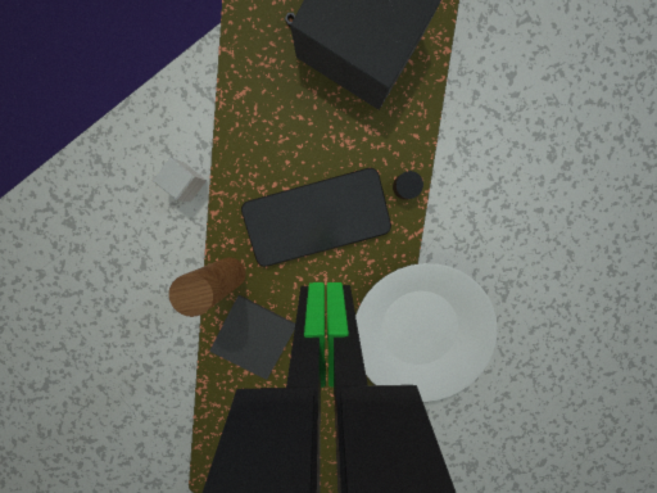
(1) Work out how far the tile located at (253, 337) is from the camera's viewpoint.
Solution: 11.6 inches
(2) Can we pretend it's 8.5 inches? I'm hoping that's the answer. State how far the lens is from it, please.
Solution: 11.6 inches
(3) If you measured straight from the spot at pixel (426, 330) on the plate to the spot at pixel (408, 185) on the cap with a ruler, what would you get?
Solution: 6.3 inches
